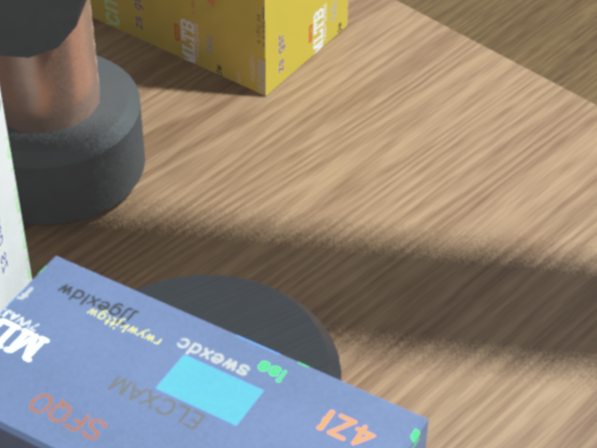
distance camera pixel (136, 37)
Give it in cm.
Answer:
64.4
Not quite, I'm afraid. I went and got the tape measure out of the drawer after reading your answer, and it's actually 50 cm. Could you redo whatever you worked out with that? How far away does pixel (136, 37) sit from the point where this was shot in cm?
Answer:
50
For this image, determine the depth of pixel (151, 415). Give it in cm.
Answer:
20.7
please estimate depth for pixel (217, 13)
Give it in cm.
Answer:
46.9
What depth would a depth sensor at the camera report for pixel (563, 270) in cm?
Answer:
42.3
